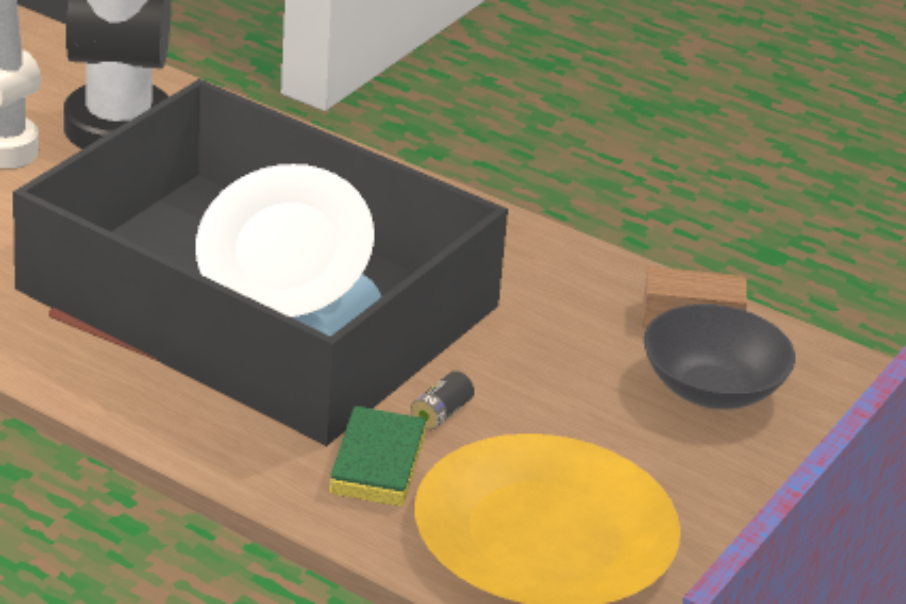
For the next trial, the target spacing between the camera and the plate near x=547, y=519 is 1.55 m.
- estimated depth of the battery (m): 2.36
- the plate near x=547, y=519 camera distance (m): 2.25
